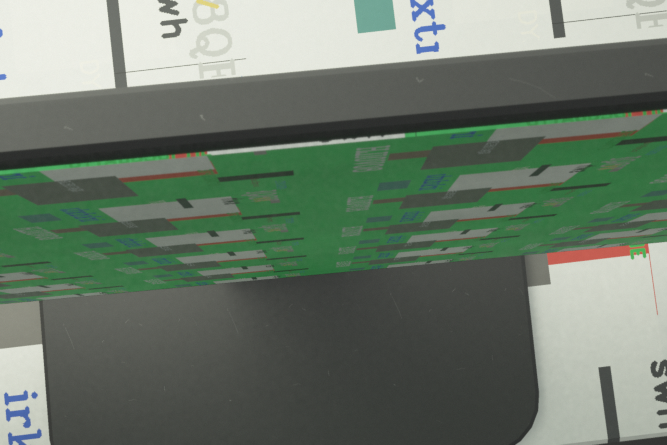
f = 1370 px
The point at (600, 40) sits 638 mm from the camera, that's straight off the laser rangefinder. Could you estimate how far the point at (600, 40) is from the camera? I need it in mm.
638 mm.
